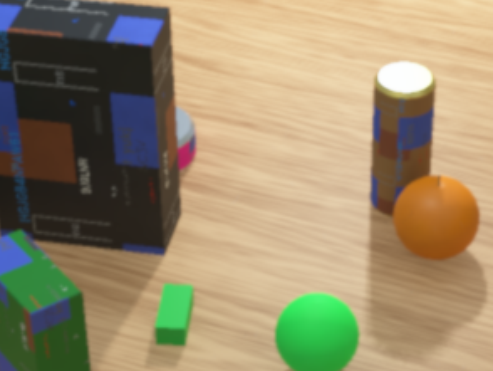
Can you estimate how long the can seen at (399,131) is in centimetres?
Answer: Approximately 11.8cm
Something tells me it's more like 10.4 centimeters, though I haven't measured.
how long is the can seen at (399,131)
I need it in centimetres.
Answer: Approximately 11.8cm
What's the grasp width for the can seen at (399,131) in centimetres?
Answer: Approximately 5.1cm
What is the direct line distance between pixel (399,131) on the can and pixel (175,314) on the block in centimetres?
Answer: Approximately 25.2cm
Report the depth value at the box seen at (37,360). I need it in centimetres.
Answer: Approximately 112.8cm
